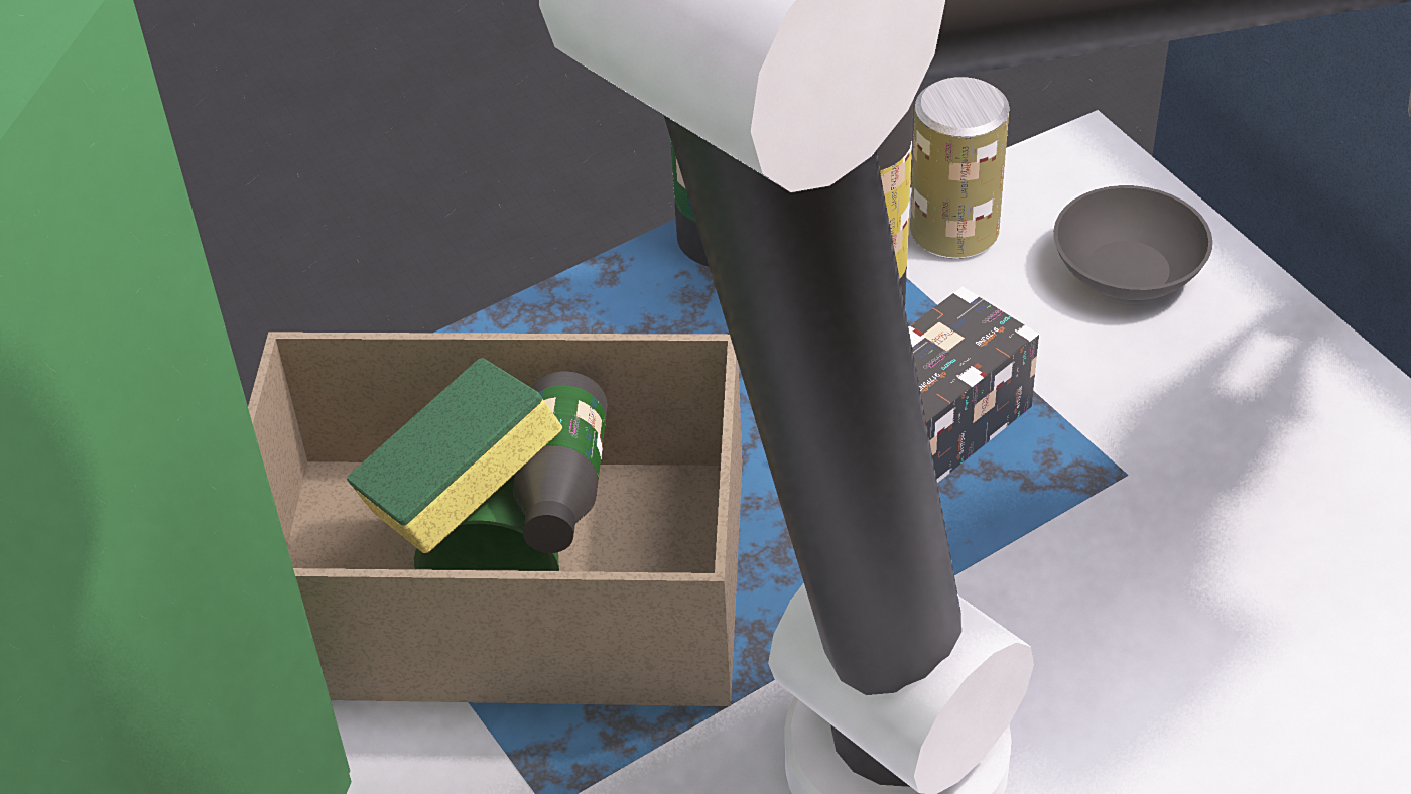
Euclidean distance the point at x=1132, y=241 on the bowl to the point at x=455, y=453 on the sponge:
0.57m
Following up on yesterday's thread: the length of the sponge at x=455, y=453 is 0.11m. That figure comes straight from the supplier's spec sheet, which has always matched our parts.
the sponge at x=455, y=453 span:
0.11m
